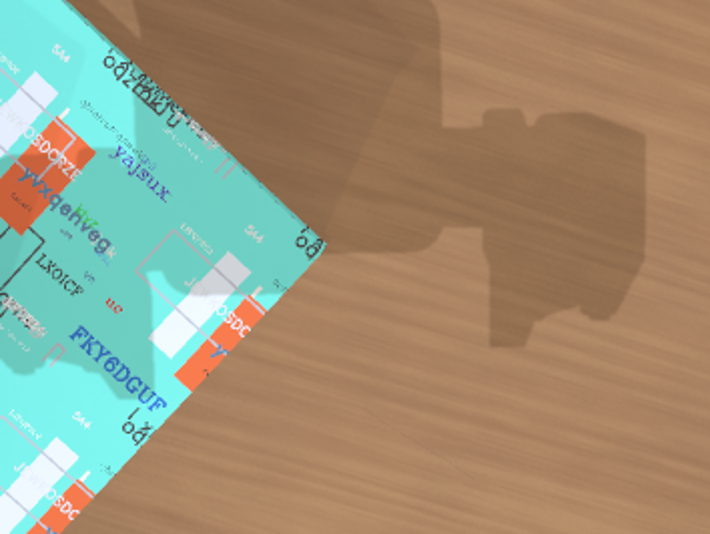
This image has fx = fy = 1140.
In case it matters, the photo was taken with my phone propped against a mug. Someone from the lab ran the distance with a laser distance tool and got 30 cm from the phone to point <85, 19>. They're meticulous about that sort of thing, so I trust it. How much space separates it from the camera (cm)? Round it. 30 cm from the camera.
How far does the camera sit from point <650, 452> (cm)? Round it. The camera is 31 cm from point <650, 452>.
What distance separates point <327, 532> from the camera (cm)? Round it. 31 cm.
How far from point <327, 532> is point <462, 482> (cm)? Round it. I get 4 cm.
